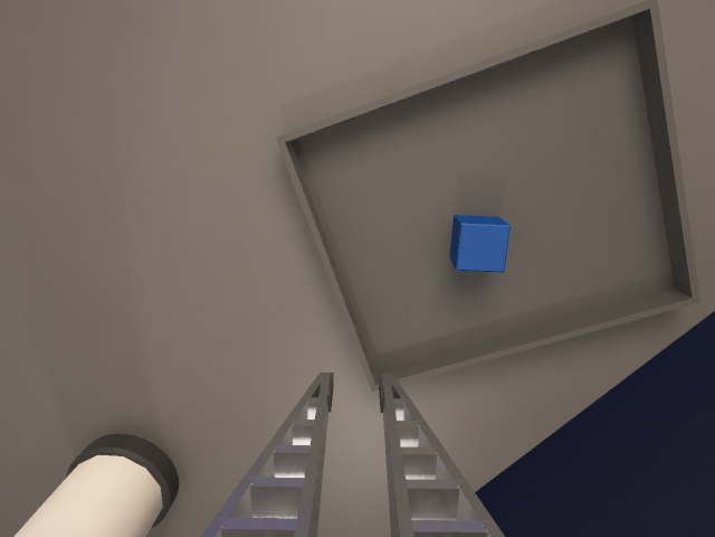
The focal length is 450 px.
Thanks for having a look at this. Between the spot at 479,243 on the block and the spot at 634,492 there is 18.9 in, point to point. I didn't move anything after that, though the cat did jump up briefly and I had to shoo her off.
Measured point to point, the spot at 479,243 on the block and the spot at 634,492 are 18.9 in apart.
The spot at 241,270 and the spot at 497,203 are 6.2 in apart.
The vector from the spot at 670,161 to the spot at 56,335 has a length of 14.9 in.
